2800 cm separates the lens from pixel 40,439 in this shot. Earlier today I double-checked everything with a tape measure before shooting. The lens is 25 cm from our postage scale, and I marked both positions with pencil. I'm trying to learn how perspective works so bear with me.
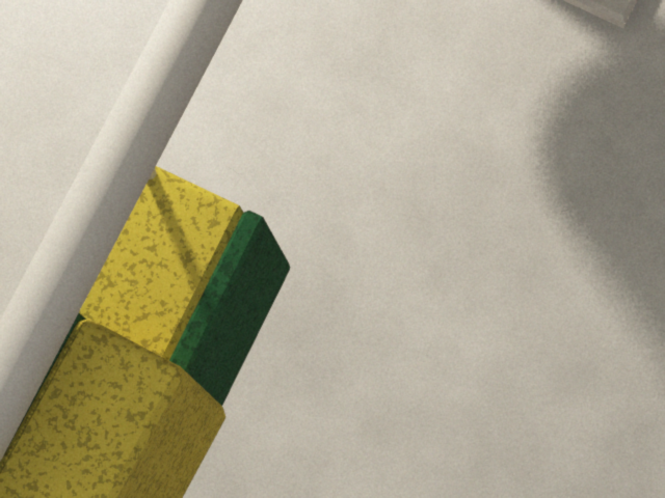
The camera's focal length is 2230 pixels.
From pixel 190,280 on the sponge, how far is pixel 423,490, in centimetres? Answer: 28.2 cm
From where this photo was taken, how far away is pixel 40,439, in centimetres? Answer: It looks closer to 56.2 cm, so I'd double-check that 2800 cm.
